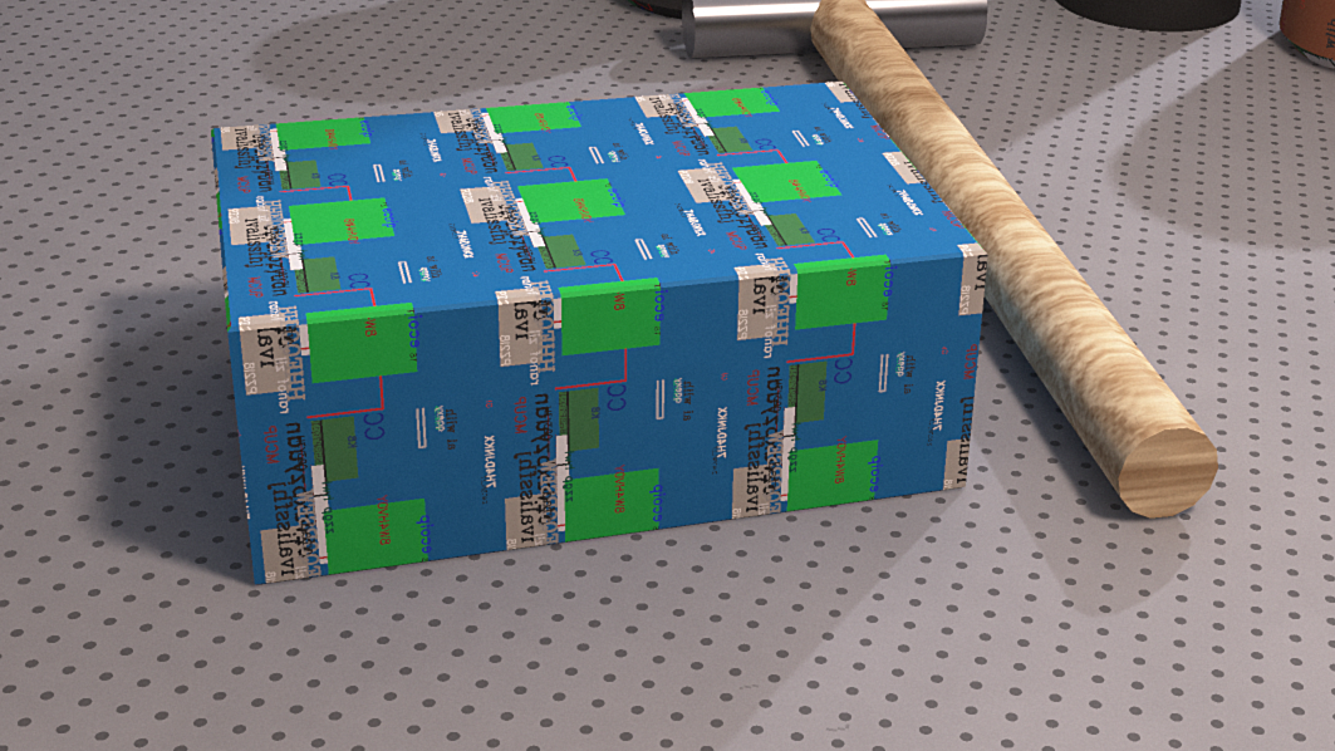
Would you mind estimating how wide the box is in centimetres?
16.4
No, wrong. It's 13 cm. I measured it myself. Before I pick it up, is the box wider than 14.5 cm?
no
